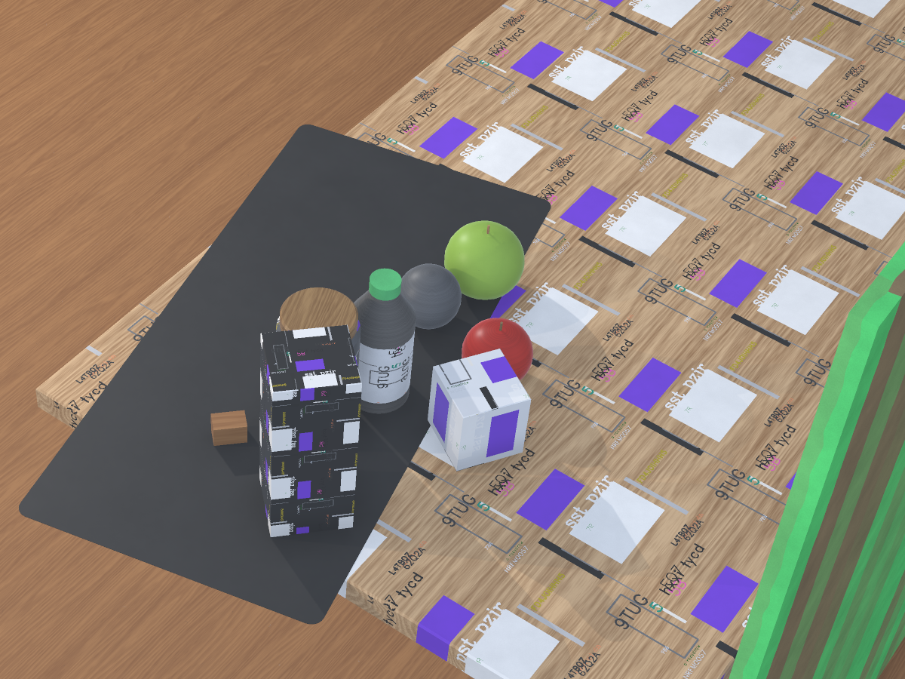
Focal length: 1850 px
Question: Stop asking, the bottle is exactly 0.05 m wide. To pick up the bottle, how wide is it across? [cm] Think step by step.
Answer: Physical span = 5.0 cm (from the question)
Answer: 5.0 cm
